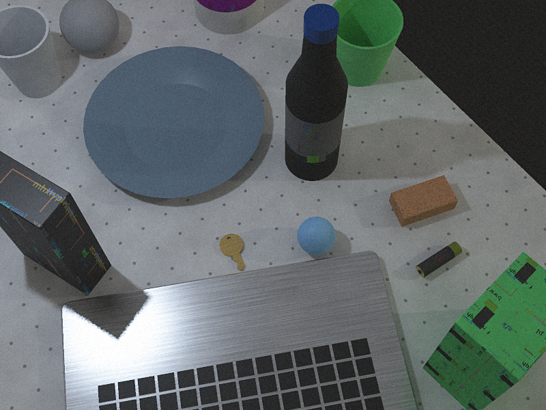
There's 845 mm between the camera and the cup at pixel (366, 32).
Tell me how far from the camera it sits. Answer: 845 mm.
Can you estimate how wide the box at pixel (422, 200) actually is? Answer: 37 mm.
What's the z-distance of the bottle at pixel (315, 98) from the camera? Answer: 656 mm.
